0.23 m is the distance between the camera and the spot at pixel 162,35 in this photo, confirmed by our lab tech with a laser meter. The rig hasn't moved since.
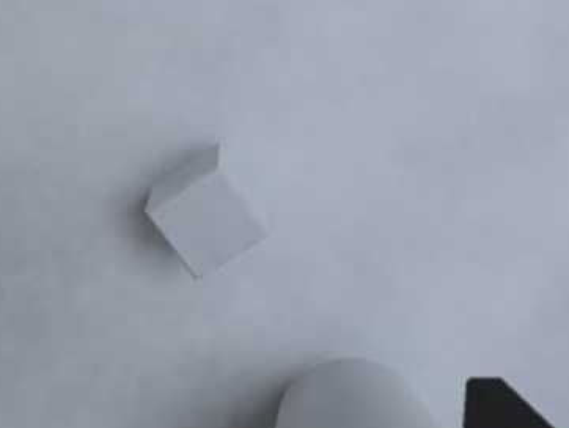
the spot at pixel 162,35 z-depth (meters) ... 0.23
